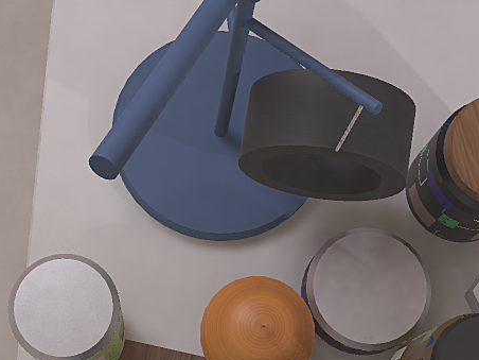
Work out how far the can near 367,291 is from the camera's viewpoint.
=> 68.8 cm
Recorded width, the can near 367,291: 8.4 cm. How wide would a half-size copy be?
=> 4.2 cm
